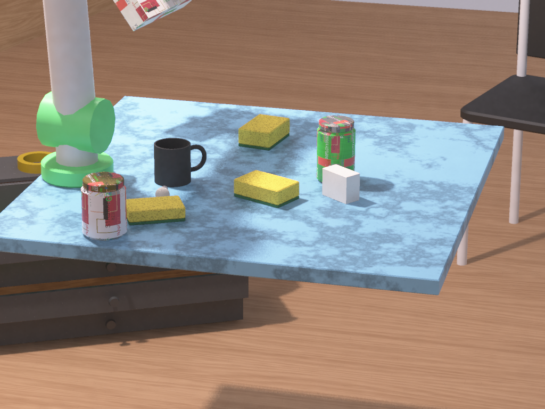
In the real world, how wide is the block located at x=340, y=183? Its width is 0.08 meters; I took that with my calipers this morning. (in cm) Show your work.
Actual span = 8.0 cm, as given
There's nothing to calculate: the width is 8.0 cm.
